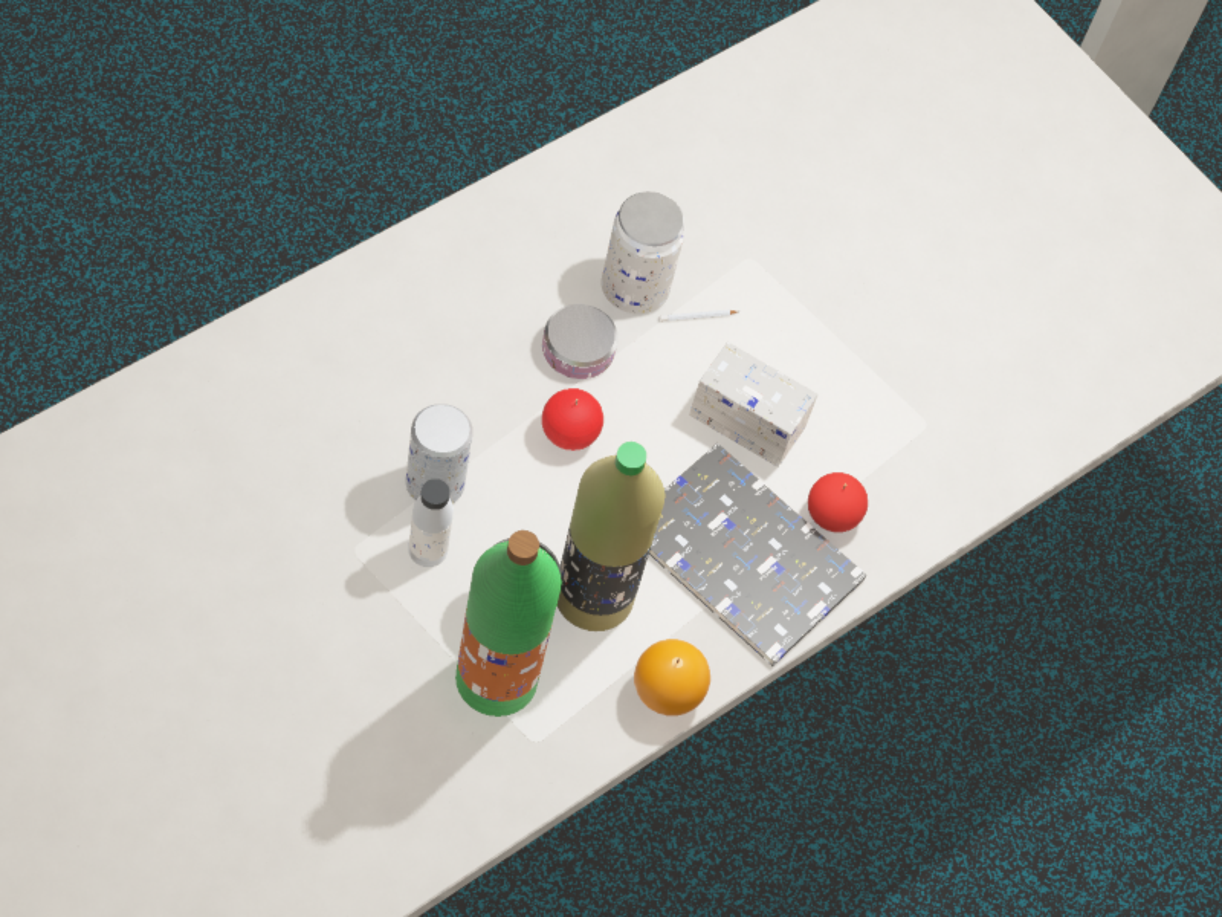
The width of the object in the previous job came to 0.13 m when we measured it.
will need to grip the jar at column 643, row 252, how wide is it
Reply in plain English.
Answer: Looks like 0.08 m.
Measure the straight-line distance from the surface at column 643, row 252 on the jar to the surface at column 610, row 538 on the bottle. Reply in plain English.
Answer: Just about 0.42 m.
